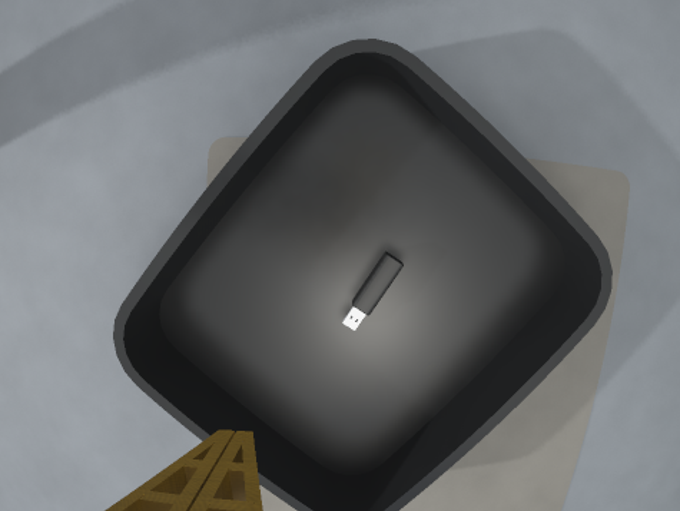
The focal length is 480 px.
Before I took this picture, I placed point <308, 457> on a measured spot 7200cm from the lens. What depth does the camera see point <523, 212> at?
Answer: 25.3cm
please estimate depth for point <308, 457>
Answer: I think there's been a mix-up: it looks like 28.4cm, not 7200cm.
